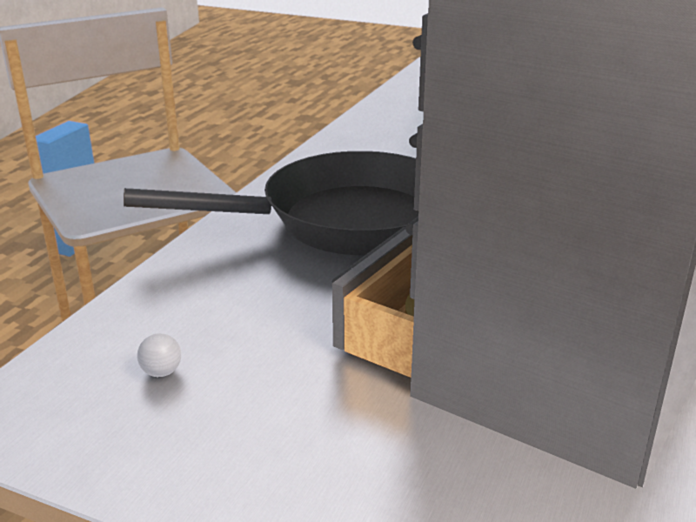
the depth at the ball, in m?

Measured from the camera, the ball is 0.732 meters away.

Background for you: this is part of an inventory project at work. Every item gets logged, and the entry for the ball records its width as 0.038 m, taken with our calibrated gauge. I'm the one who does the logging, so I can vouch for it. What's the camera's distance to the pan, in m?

The camera is separated from the pan by 1.077 meters.

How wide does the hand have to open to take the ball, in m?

The width of the ball is 0.038 meters.

